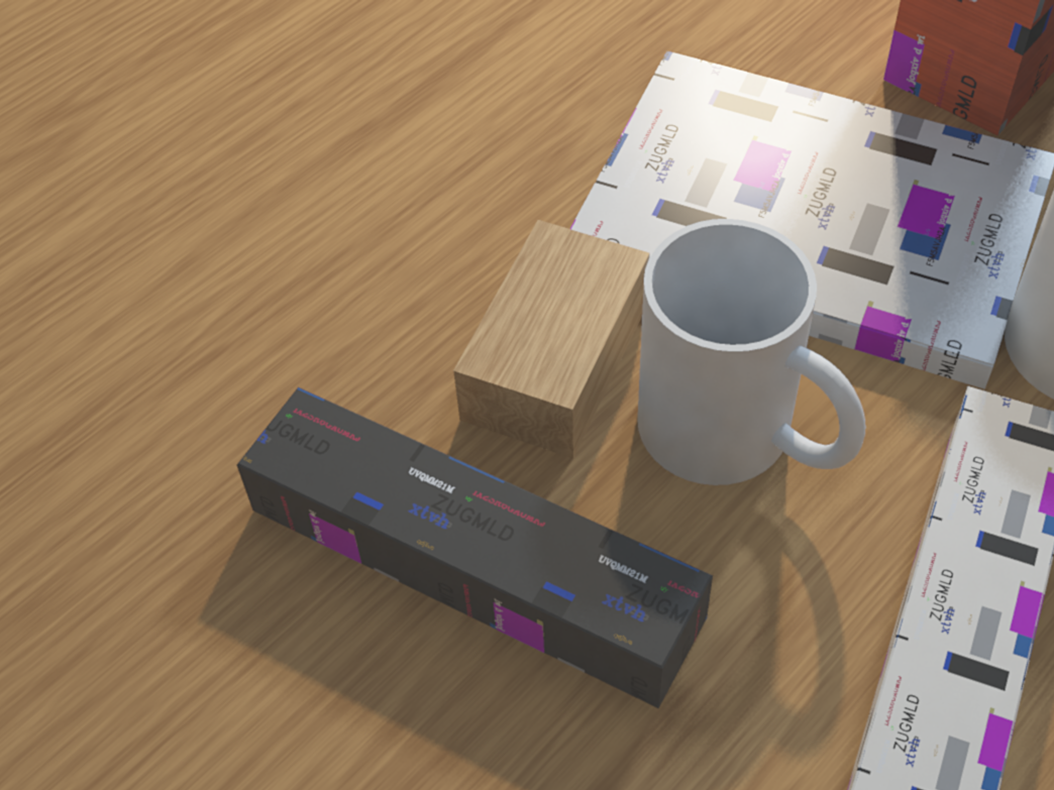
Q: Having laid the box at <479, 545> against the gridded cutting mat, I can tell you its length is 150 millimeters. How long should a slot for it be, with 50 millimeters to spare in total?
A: 200 millimeters
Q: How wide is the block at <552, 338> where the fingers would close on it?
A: 48 millimeters
